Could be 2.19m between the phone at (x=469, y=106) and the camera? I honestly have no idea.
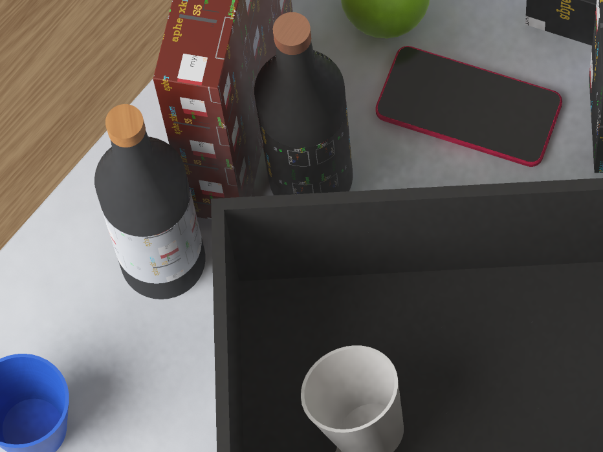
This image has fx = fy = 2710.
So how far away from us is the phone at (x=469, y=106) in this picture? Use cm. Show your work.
True size ~ 15.8 cm
Edges: (386, 80), (552, 132)
Apparent size = sqrt((552 - 386)**2 + (132 - 80)**2) = 174 px
Depth = focal length * true size / apparent size = 2710 * 15.8 / 174 = 246.1 cm
